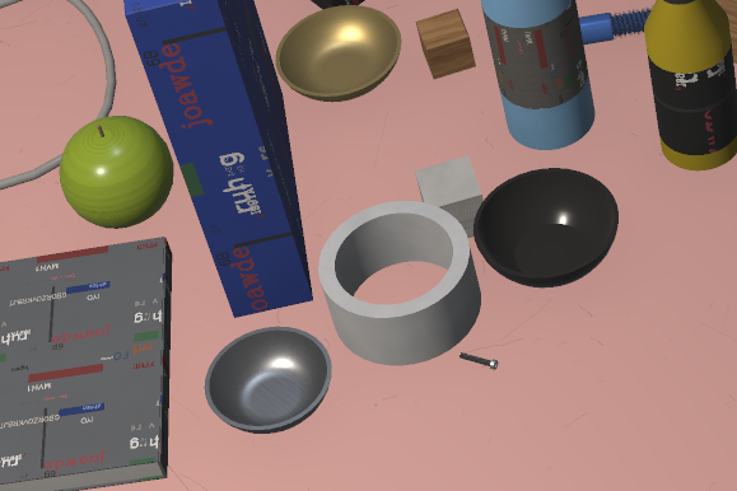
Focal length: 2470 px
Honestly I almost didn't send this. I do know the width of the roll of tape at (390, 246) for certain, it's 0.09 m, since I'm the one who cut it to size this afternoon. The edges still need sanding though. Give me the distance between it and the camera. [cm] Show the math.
Real size = 9.0 cm (your figure)
Edges: (328, 301), (473, 265)
Size in pixels = sqrt((473 - 328)**2 + (301 - 265)**2) = 149 px
Distance from the camera = focal length * real size / size in pixels = 2470 * 9.0 / 149 = 149.2 cm
